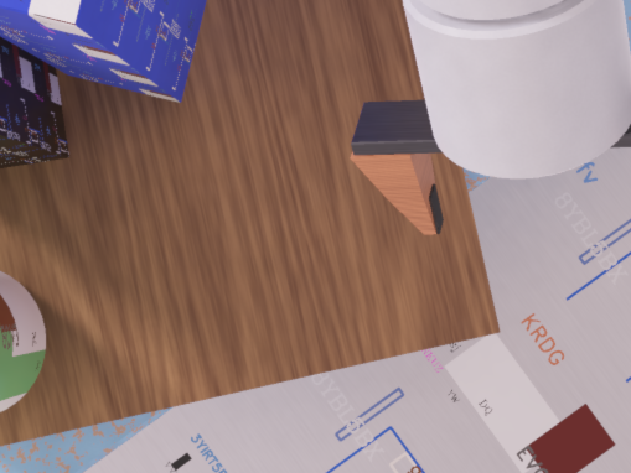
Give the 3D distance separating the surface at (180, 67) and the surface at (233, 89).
approximately 3.9 centimetres
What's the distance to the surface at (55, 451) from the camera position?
approximately 92 centimetres
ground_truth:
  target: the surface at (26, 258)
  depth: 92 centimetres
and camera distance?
92 centimetres
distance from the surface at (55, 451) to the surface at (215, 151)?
approximately 16.4 centimetres
